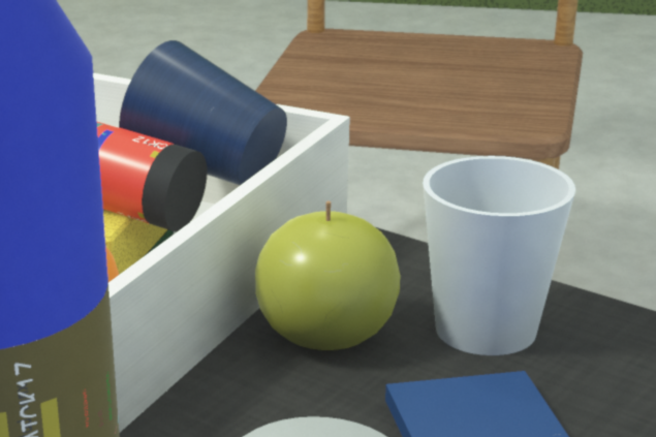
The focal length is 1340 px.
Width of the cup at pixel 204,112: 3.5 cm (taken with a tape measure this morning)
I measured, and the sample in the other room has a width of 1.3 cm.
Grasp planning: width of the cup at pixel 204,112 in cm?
3.5 cm

